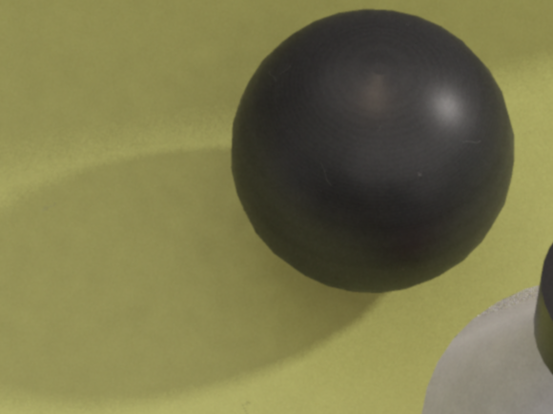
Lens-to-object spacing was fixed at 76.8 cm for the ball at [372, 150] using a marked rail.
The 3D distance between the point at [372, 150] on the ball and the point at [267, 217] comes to 3.2 cm.
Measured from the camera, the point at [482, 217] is 78.6 cm away.
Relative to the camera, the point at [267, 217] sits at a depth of 78.5 cm.
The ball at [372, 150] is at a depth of 76.8 cm.
